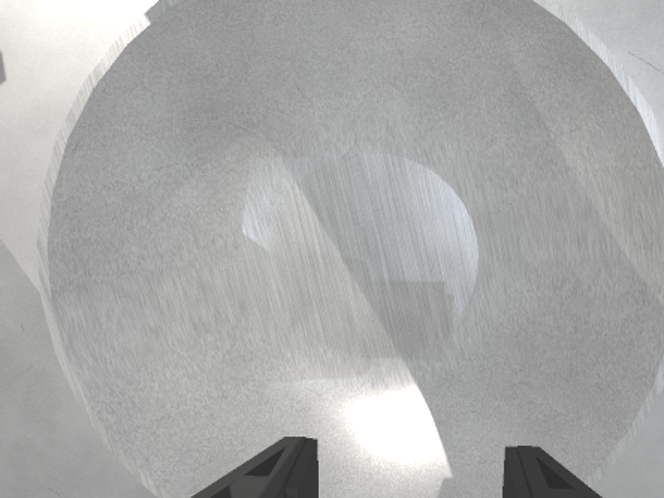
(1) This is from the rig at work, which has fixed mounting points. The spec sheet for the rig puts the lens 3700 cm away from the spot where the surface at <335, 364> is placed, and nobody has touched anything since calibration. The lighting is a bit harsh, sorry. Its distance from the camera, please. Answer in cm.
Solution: I think there's been a mix-up: it looks like 21.3 cm, not 3700 cm.
